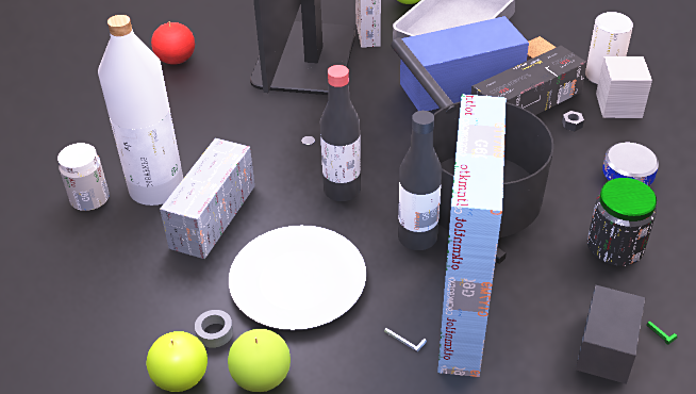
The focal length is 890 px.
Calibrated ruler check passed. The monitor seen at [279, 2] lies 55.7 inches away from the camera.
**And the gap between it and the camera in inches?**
55.7 inches

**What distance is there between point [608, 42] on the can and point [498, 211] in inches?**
28.5 inches

